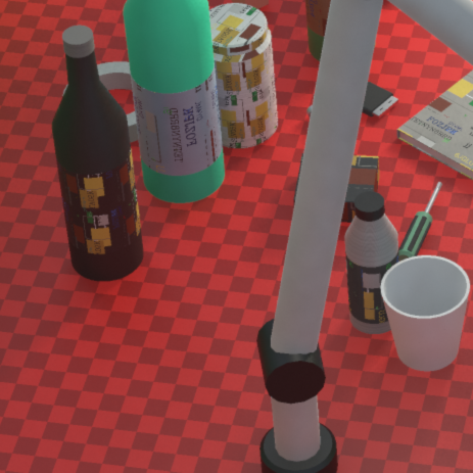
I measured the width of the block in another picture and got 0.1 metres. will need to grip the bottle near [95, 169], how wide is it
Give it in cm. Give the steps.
Distance from the camera ~ 291.4 cm
Endpoints: (56, 158), (130, 148)
Size in the image = sqrt((130 - 56)**2 + (158 - 148)**2) = 75 px
Focal length ~ 2900 px
Real size = distance from the camera * size in the image / focal length = 291.4 * 75 / 2900 = 7.5 cm
